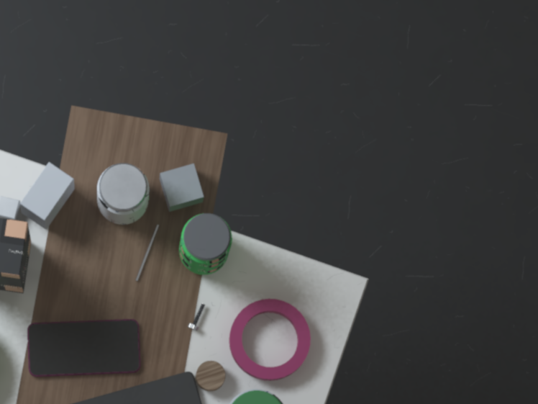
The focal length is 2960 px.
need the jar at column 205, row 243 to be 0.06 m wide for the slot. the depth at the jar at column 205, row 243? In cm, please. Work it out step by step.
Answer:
True size ≈ 6.6 cm
Endpoints: (180, 239), (230, 249)
Apparent size = √((230 − 180)² + (249 − 239)²) = 51 px
Depth = focal length × true size ÷ apparent size = 2960 × 6.6 ÷ 51 = 383.1 cm
